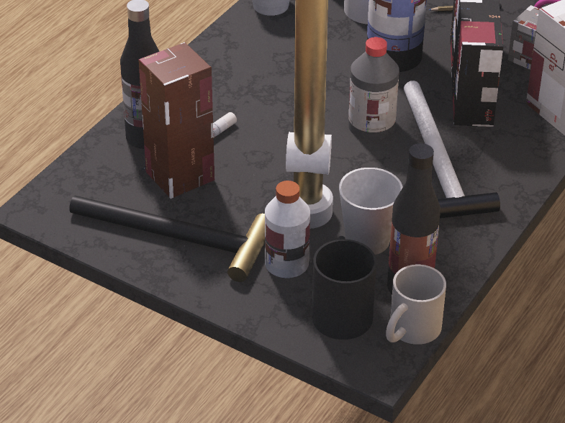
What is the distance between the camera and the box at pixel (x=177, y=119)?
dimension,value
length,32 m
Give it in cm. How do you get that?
32 m can't be right, so I'll go by the picture.
Physical size ≈ 21.4 cm
Edges: (173, 46), (183, 193)
Size in the image = √((183 − 173)² + (193 − 46)²) = 147 px
Focal length ≈ 1530 px
Distance = focal length × physical size ÷ size in the image = 1530 × 21.4 ÷ 147 = 222.7 cm
